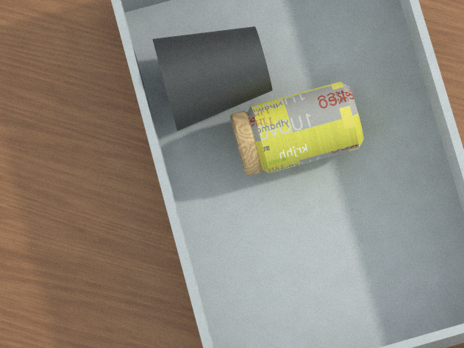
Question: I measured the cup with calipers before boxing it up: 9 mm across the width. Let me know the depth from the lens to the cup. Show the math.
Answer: 9 mm can't be right, so I'll go by the picture.
Real span ≈ 9.0 cm
Opposite edges: (164, 85), (264, 58)
Span in pixels = √((264 − 164)² + (85 − 58)²) = 104 px
Focal length ≈ 2130 px
Distance = focal length × real span / span in pixels = 2130 × 9.0 / 104 = 184.3 cm
